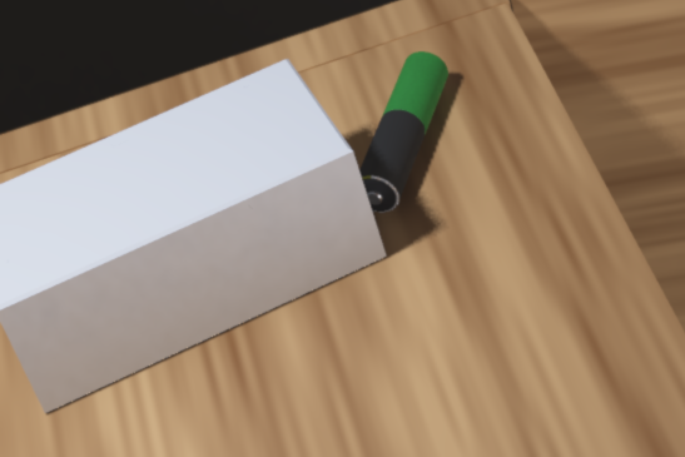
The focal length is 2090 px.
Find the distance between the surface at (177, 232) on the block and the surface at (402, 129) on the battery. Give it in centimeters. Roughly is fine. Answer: 6
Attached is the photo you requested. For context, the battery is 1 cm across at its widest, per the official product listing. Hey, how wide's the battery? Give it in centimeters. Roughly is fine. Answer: 1
